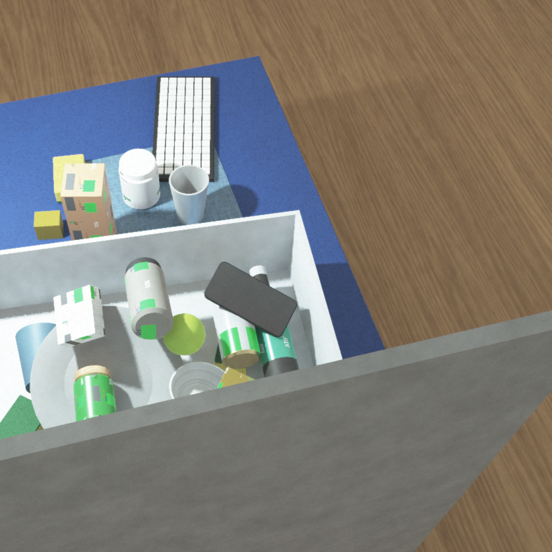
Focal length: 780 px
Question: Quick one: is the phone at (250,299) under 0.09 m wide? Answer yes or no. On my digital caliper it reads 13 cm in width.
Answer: no

